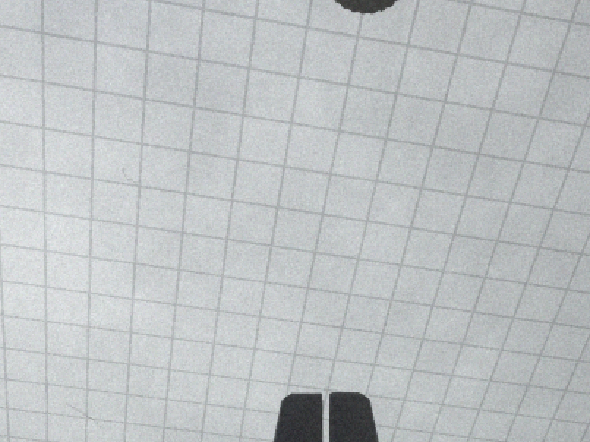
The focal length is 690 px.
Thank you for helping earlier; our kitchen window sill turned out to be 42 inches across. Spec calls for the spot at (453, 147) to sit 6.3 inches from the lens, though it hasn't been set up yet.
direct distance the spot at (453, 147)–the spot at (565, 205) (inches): 1.8
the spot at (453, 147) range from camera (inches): 8.6
